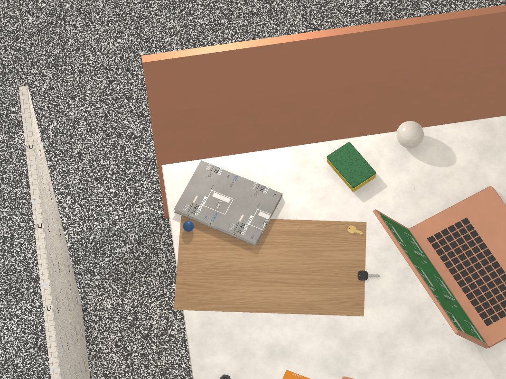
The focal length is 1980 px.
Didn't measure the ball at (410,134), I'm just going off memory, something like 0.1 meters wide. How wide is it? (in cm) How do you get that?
Depth ≈ 476.0 cm
Endpoints: (396, 134), (423, 134)
Span in the image = 423 − 396 = 27 px
True span = depth × span in the image / focal length = 476.0 × 27 / 1980 = 6.5 cm
